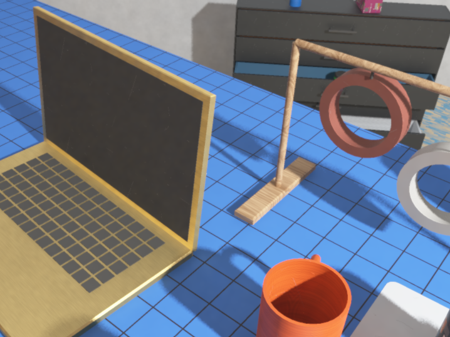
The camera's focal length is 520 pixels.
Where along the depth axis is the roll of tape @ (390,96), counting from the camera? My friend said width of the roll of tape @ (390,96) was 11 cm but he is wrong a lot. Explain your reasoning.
Physical span ≈ 10.4 cm
Edges: (320, 99), (408, 129)
Span in pixels = √((408 - 320)² + (129 - 99)²) = 93 px
Depth = focal length × physical span / span in pixels = 520 × 10.4 / 93 = 58.2 cm
